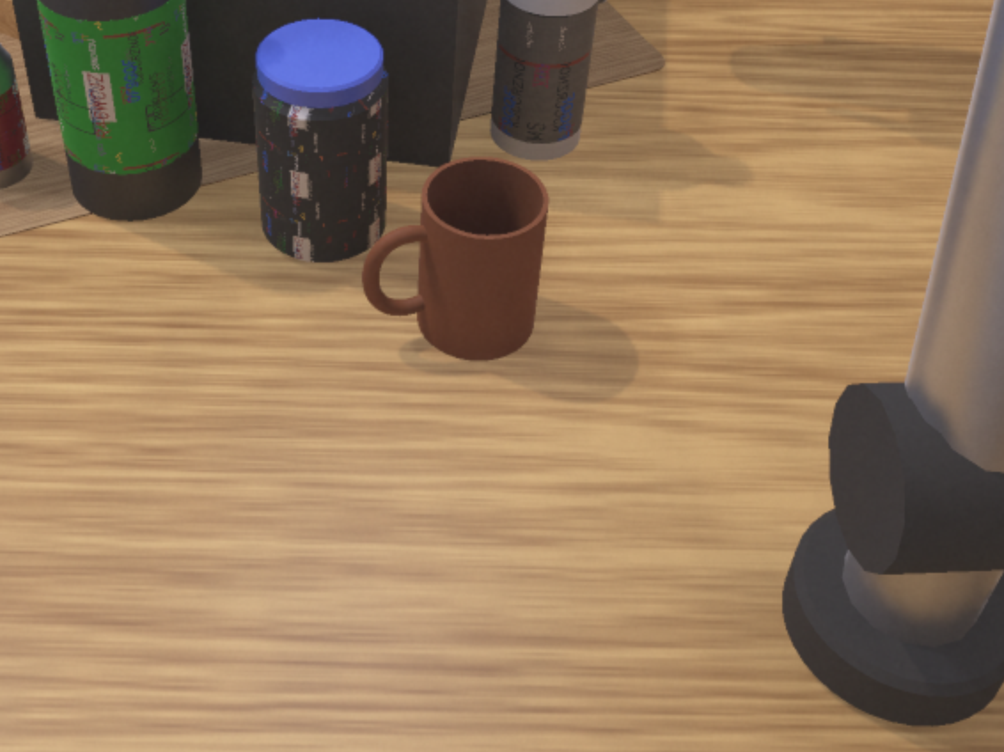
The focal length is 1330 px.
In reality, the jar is 7.7 centimeters wide.
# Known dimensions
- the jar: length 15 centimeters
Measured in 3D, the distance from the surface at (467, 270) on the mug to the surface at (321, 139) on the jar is 11.7 centimeters.
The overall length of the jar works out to 15 centimeters.
